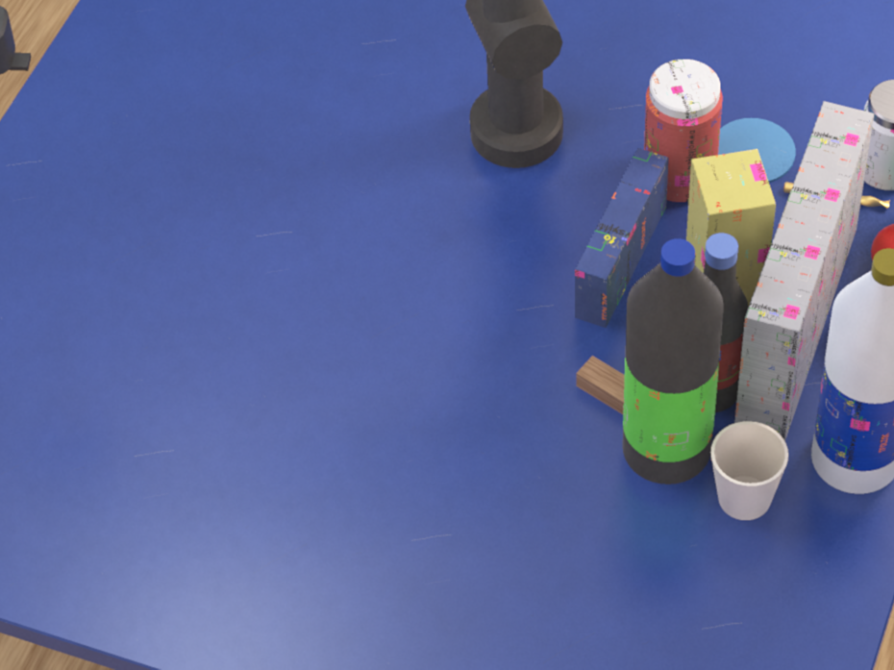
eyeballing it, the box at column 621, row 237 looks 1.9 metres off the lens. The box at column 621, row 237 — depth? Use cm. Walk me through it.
Physical size ≈ 19.3 cm
Edges: (580, 319), (662, 154)
Size in pixels = √((662 − 580)² + (319 − 154)²) = 184 px
Focal length ≈ 2370 px
Depth = focal length × physical size ÷ size in pixels = 2370 × 19.3 ÷ 184 = 248.6 cm
